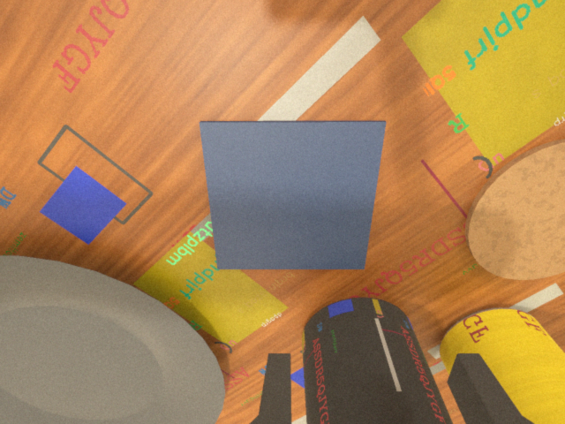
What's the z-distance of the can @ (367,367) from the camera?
16.8 cm.
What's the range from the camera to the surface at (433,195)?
18 cm.
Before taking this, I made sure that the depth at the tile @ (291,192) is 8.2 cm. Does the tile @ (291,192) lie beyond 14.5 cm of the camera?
No.
